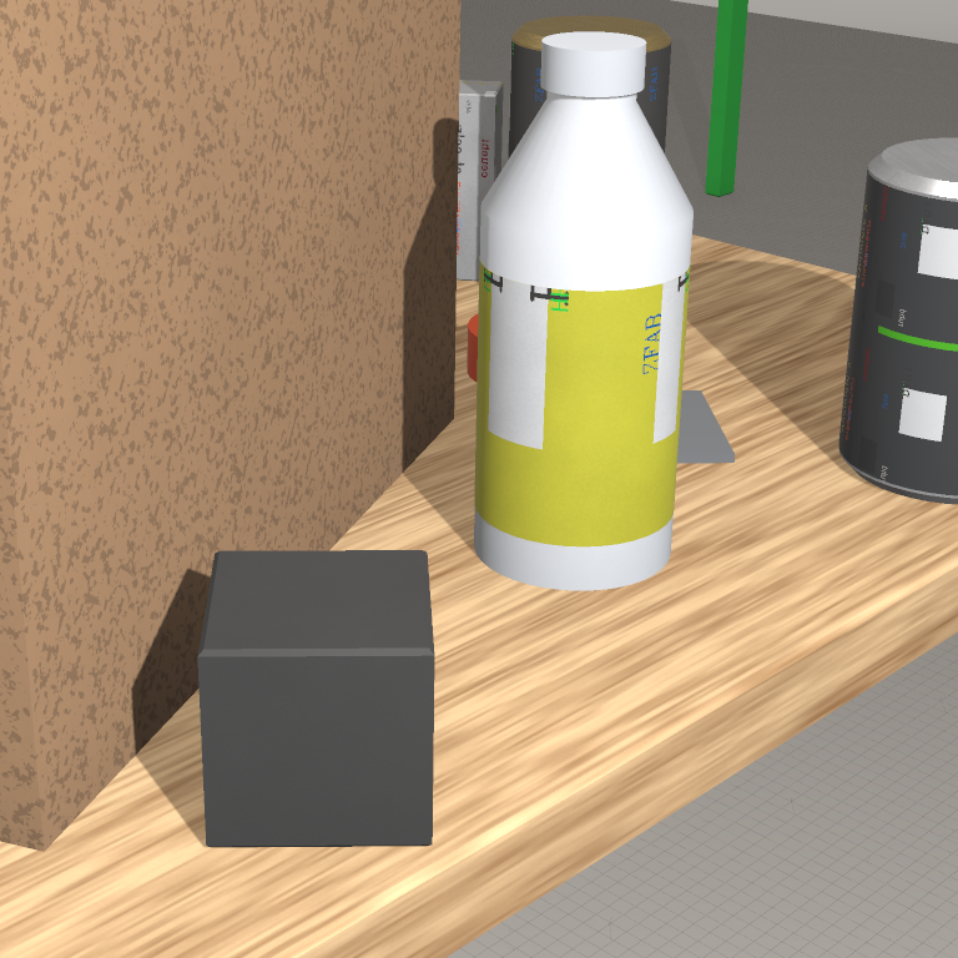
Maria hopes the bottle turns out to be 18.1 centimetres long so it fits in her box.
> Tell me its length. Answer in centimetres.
16.7 centimetres
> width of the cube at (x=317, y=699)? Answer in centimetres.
5.4 centimetres
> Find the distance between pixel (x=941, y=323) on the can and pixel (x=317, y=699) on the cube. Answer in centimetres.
28.2 centimetres
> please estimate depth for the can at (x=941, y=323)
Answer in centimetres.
61 centimetres
